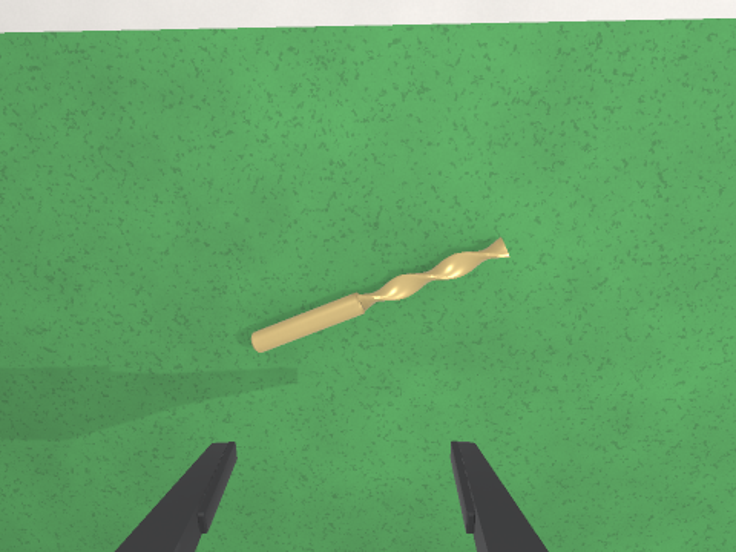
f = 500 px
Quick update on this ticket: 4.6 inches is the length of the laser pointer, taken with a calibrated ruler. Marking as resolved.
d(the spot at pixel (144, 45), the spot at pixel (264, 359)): 5 inches
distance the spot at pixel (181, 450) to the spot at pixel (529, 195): 7.4 inches
